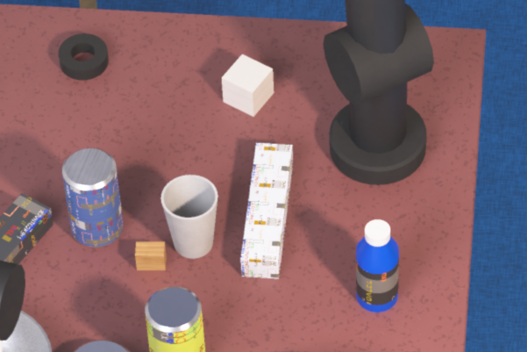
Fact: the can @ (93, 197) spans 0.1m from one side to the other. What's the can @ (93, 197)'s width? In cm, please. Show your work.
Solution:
Actual size = 10.0 cm (from the question)
No estimate is needed, so the answer is 10.0 cm.
